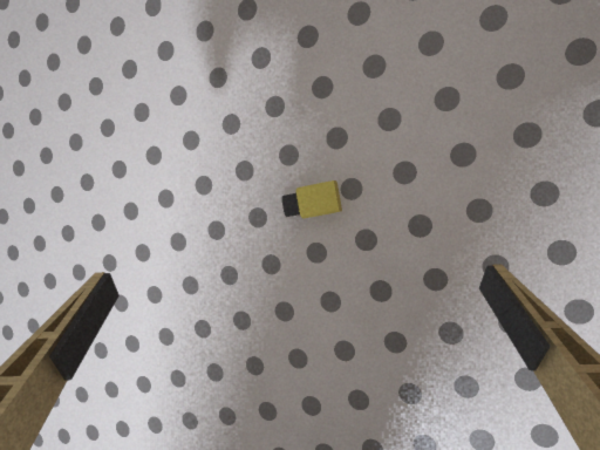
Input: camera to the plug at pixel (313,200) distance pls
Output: about 7.1 inches
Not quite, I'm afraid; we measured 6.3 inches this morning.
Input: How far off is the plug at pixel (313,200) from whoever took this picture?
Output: 6.3 inches
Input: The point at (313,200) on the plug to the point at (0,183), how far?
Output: about 8.2 inches
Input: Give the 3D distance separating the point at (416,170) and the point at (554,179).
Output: about 2.1 inches
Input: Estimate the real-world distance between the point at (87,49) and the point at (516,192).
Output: about 9.1 inches
